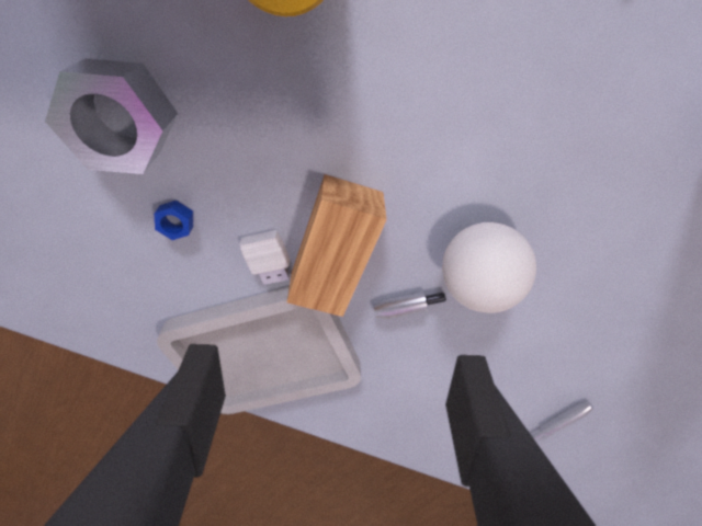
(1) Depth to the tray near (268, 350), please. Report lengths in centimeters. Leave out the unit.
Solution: 27.6
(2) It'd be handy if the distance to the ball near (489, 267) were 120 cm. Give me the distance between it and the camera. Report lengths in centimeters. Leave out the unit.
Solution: 19.5
